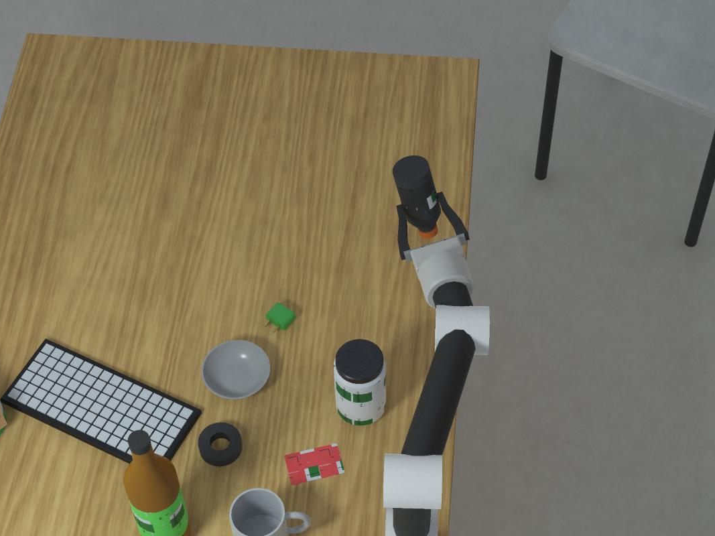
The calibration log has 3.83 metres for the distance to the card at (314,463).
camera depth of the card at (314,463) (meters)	3.83
